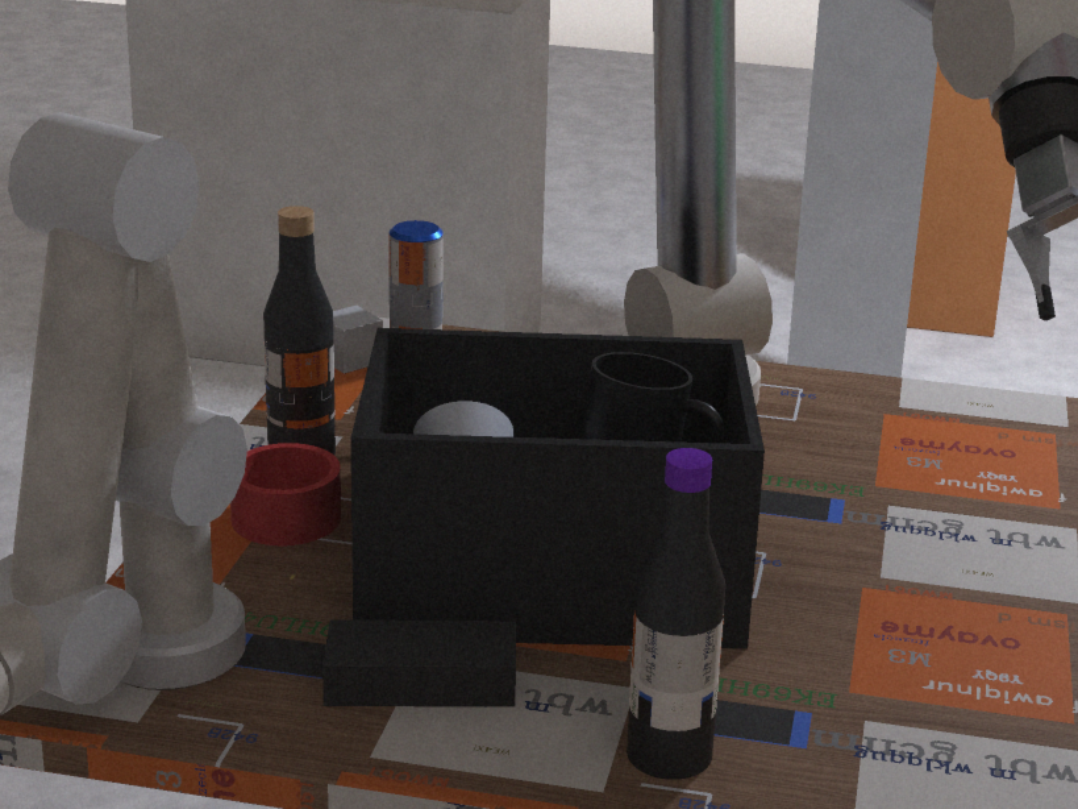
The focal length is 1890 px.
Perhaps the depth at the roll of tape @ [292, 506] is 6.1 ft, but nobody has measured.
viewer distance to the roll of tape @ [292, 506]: 5.1 ft
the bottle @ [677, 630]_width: 0.2 ft
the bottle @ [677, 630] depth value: 4.1 ft
